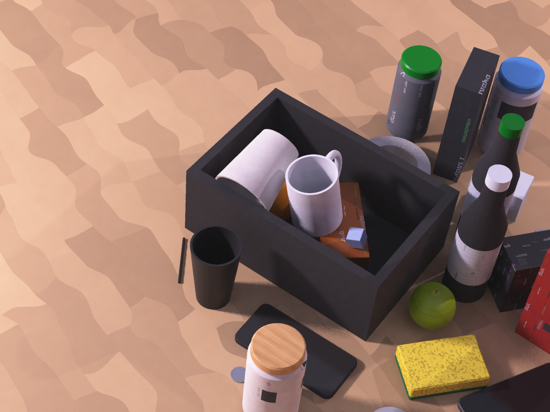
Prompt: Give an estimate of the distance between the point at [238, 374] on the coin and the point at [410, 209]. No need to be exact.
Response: Approx. 0.3 metres

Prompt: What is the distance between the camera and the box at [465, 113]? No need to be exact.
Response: Approx. 1.7 metres

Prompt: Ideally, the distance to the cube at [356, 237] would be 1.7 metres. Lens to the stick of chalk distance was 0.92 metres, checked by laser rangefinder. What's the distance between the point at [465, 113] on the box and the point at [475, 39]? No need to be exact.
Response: Approx. 0.3 metres

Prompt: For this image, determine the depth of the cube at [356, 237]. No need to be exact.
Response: Approx. 1.6 metres

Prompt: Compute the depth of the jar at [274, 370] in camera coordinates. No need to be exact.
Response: Approx. 1.4 metres

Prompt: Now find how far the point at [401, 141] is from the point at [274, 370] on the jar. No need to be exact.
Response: Approx. 0.5 metres

